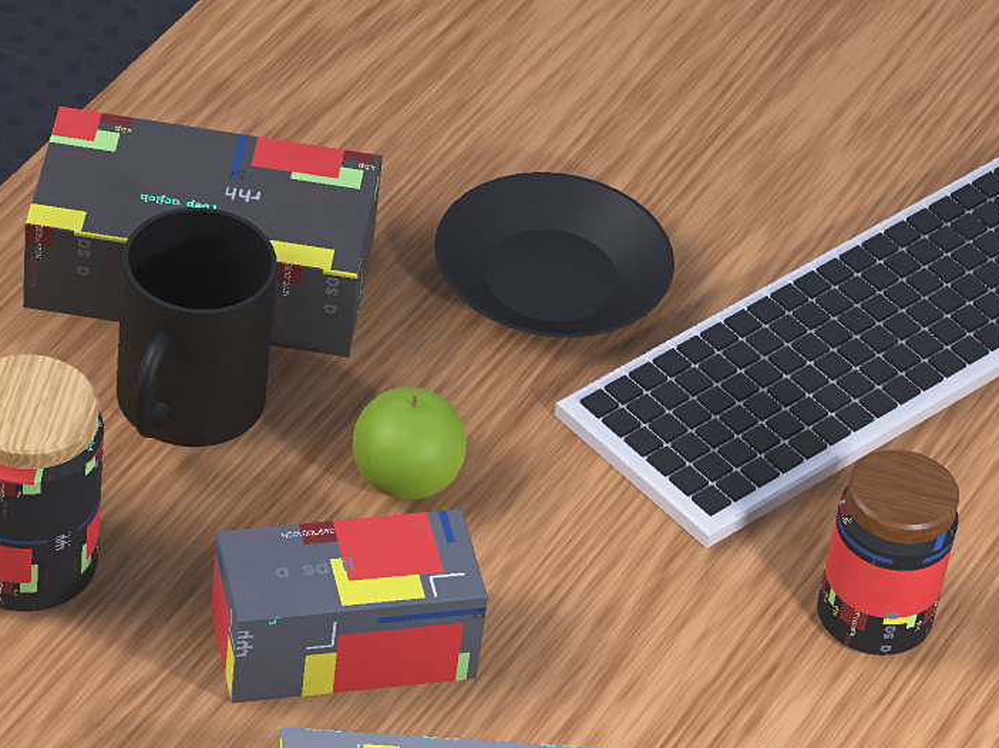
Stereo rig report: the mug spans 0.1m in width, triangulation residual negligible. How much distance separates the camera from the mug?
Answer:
about 2.89m
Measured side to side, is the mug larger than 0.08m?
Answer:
yes
